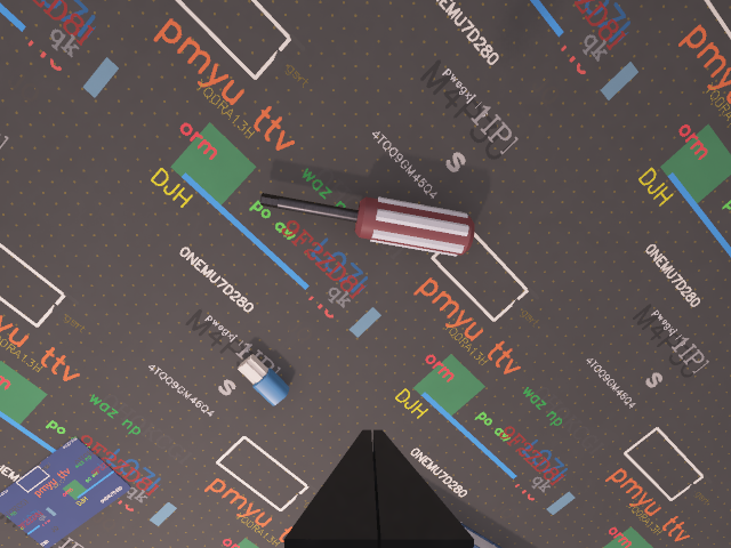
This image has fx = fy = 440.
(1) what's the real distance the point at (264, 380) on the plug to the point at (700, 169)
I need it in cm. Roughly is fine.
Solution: about 30 cm
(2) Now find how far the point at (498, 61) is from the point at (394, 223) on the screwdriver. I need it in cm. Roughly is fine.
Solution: about 11 cm
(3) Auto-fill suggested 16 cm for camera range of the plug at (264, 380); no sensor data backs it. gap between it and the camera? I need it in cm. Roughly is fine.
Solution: about 28 cm
